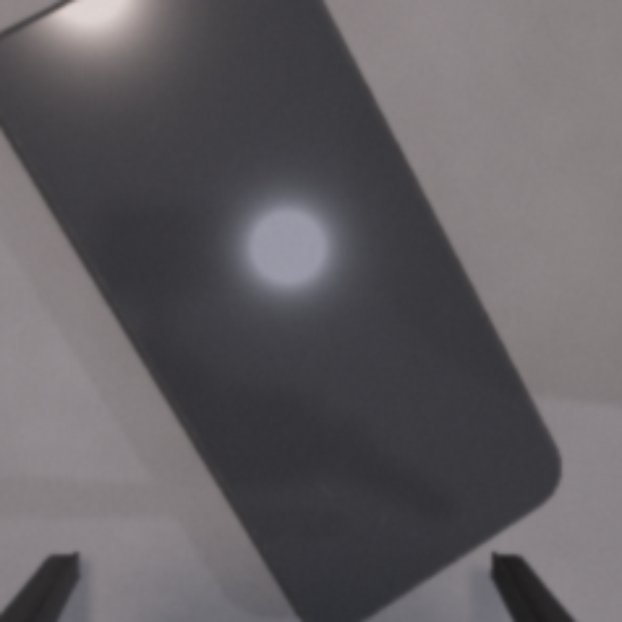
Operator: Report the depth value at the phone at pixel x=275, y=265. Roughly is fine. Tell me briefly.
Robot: Close to 6 in.
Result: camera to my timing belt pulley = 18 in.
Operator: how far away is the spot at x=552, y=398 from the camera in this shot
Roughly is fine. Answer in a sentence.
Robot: Its depth is about 7 in.
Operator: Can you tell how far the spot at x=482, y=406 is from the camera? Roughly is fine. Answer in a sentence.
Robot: It's roughly 6 in from the lens.
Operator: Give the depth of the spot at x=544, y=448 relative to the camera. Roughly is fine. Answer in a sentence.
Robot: The spot at x=544, y=448 sits about 6 in away.
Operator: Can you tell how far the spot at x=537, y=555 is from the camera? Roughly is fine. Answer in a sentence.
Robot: It's about 7 in away.
